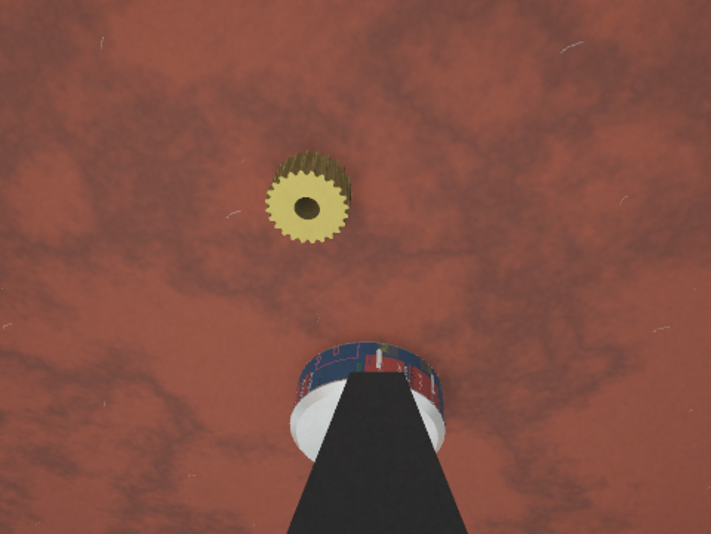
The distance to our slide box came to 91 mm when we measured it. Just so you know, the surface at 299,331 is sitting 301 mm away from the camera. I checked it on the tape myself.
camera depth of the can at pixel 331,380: 280 mm.
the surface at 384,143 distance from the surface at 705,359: 215 mm.
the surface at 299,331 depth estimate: 301 mm.
